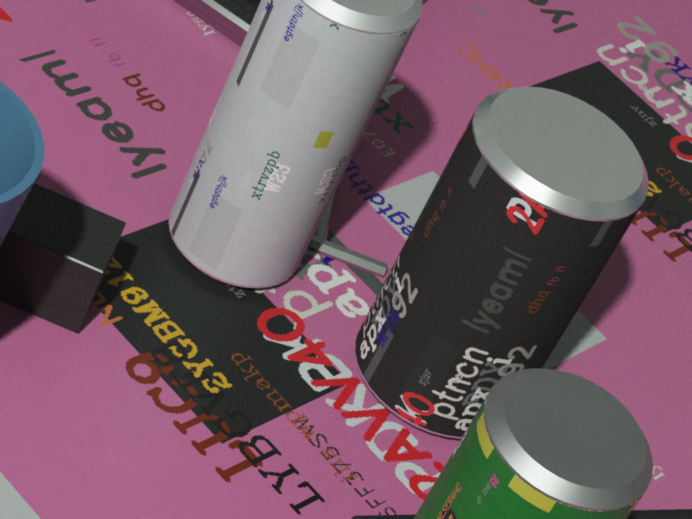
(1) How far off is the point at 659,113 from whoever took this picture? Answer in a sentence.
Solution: The point at 659,113 has a depth from the camera of 1023 mm.
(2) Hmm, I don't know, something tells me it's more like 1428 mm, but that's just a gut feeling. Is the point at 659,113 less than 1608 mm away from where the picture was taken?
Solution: yes
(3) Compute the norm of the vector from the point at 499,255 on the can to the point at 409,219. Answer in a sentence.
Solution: The straight-line distance between the point at 499,255 on the can and the point at 409,219 is 150 mm.
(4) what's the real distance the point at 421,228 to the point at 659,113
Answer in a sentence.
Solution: Taking depth into account, the point at 421,228 and the point at 659,113 are 278 mm apart.
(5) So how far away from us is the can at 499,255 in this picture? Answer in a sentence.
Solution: The can at 499,255 has a depth from the camera of 750 mm.
